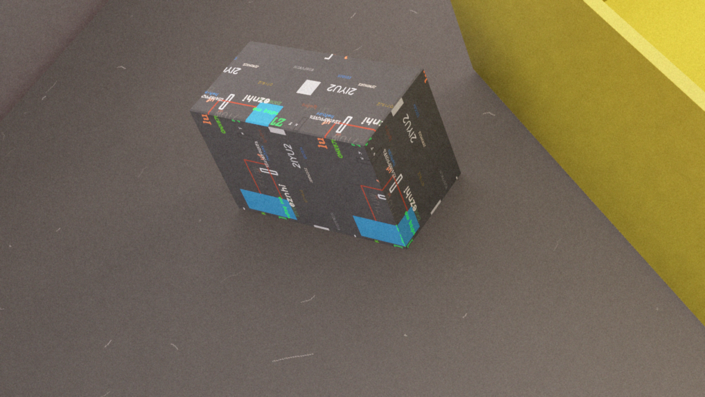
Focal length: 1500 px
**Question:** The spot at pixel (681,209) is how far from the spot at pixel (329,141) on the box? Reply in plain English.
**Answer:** About 203 mm.

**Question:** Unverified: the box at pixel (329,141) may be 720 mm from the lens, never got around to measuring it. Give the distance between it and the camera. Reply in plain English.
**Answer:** The depth is 781 mm.

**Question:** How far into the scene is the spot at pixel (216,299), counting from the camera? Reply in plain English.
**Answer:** Looks like 837 mm.

